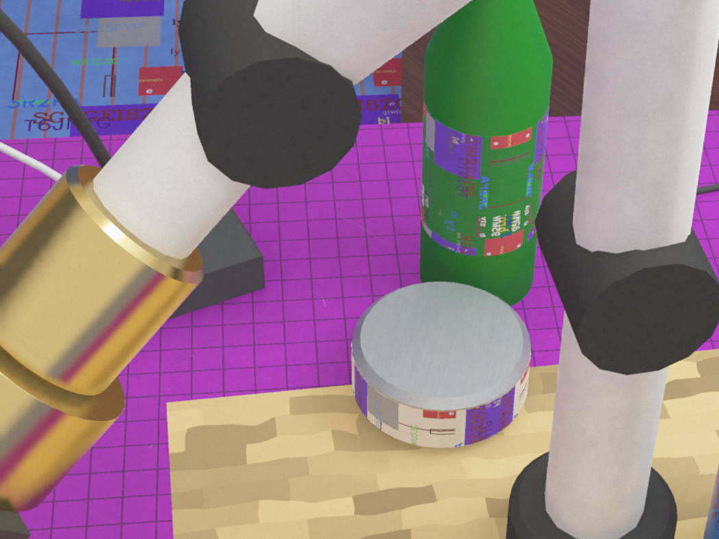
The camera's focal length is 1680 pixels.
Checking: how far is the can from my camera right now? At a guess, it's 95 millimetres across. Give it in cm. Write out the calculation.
True size: about 8.3 cm
Endpoints: (352, 358), (528, 372)
Size in pixels = sqrt((528 - 352)^2 + (372 - 358)^2) = 177 px
Depth = focal length * true size / size in pixels = 1680 * 8.3 / 177 = 78.8 cm
